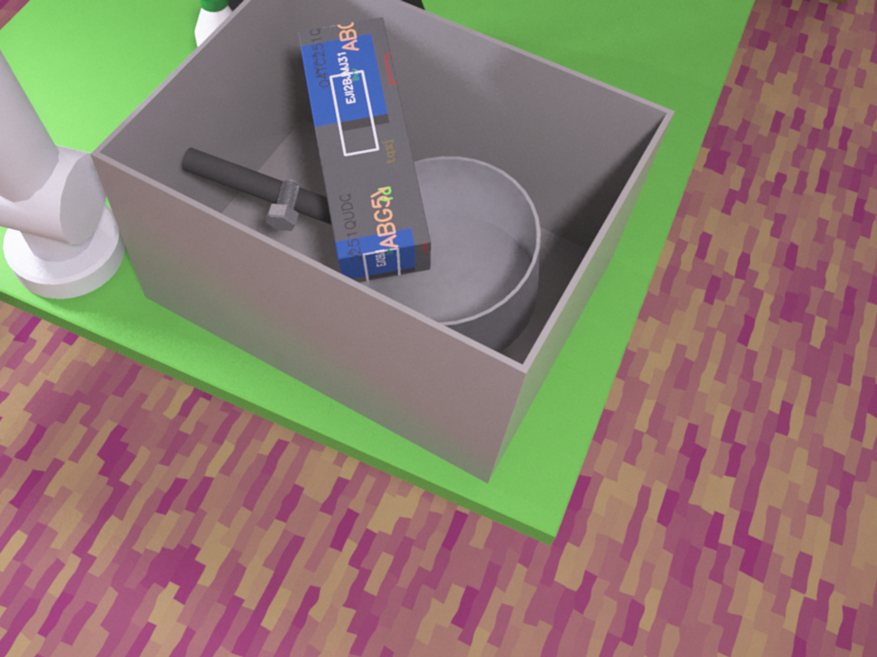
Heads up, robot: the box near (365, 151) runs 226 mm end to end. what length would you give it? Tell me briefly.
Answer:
226 mm.
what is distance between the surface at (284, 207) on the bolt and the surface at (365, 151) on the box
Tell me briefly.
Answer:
I get 90 mm.
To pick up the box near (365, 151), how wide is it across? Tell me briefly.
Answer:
74 mm wide.
